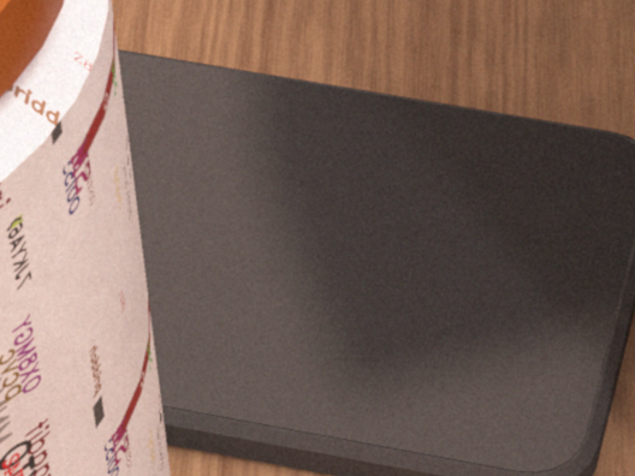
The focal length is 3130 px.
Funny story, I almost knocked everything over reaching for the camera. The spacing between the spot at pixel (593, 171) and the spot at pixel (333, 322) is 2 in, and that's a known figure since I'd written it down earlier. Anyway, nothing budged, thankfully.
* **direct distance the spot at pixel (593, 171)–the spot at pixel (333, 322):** 2 in
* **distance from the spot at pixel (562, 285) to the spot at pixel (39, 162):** 6 in
